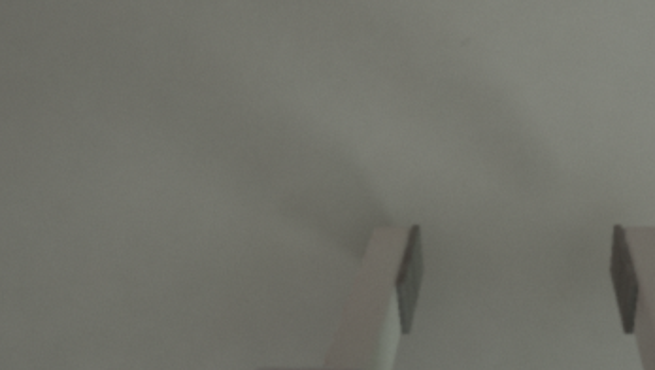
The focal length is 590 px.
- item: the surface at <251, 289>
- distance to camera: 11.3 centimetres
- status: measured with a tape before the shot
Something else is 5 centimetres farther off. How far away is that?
That would be 16.3 centimetres.

